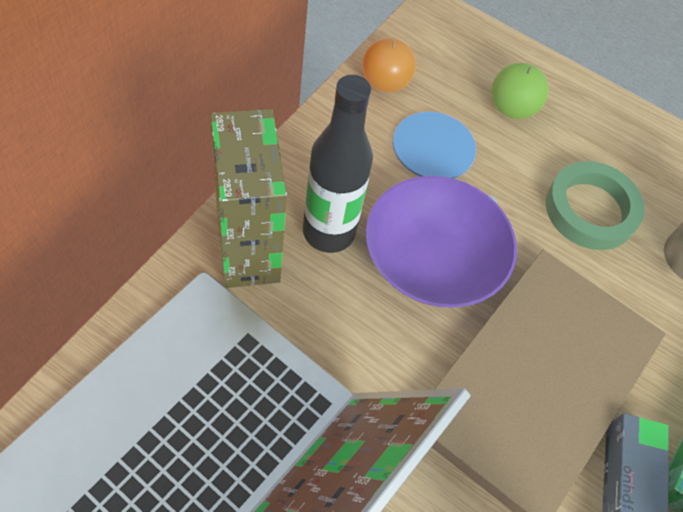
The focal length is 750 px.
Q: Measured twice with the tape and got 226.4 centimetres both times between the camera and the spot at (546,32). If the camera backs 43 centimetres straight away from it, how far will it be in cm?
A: 269.4
